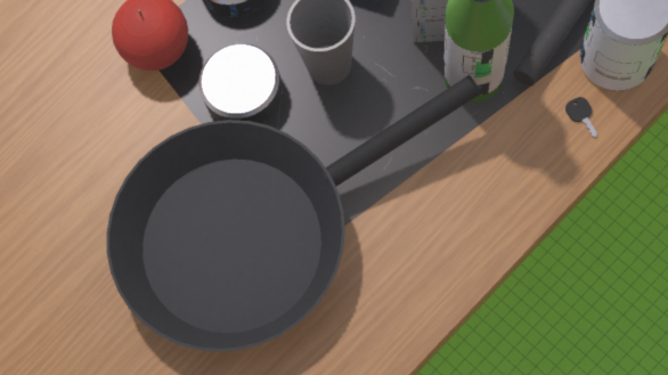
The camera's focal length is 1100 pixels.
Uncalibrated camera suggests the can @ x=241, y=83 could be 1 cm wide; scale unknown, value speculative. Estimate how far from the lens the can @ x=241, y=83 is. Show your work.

Real span ≈ 8.5 cm
Opposite edges: (200, 83), (280, 83)
Span in pixels = 280 - 200 = 80 px
Distance = focal length * real span / span in pixels = 1100 * 8.5 / 80 = 116.9 cm
